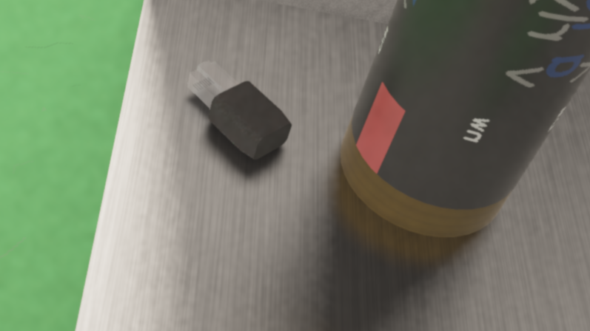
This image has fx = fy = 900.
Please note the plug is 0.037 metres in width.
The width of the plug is 0.037 metres.
